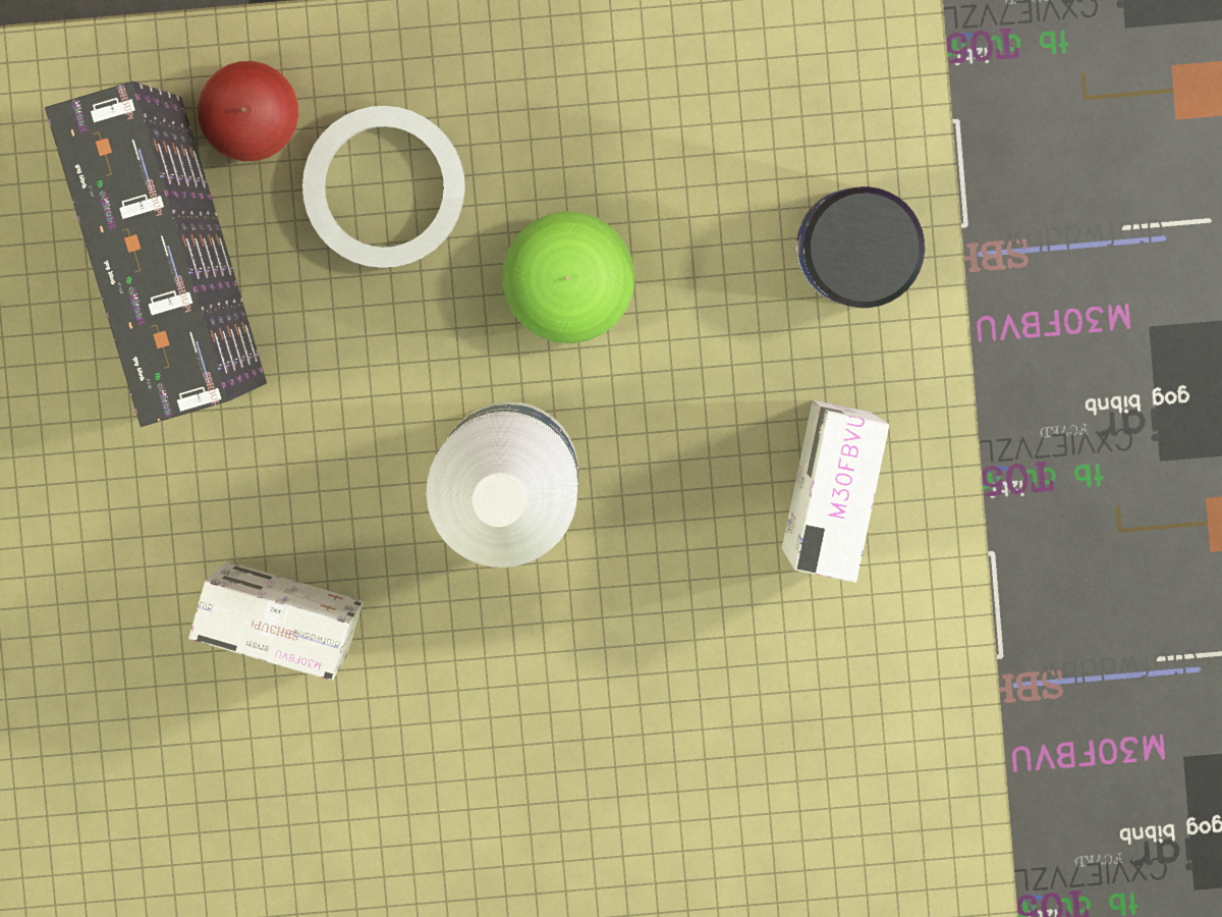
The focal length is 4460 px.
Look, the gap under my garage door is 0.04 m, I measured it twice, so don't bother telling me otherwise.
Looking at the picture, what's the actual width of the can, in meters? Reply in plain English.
The width across the can works out to 0.08 m.

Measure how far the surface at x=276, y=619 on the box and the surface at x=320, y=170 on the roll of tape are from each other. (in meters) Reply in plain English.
The Euclidean distance from the surface at x=276, y=619 on the box to the surface at x=320, y=170 on the roll of tape measures 0.3 m.

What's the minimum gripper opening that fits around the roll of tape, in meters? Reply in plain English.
Width-wise, the roll of tape comes in at 0.1 m.

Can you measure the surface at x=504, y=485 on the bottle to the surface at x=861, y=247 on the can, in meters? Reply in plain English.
In the real scene, the surface at x=504, y=485 on the bottle and the surface at x=861, y=247 on the can are separated by 0.32 m, point to point.

